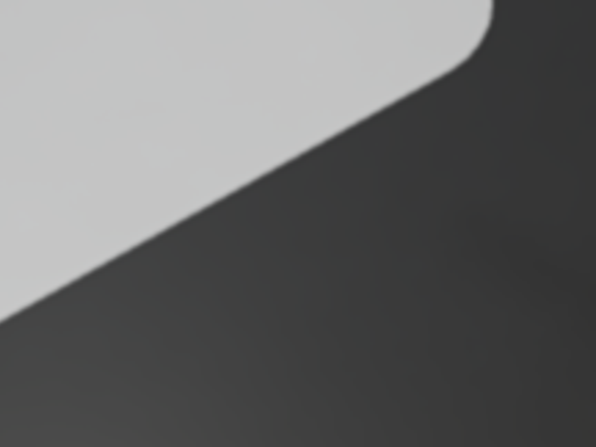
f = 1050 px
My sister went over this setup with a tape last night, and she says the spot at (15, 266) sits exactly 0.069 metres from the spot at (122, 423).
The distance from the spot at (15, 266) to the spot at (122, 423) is 0.069 metres.
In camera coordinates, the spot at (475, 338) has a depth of 0.323 metres.
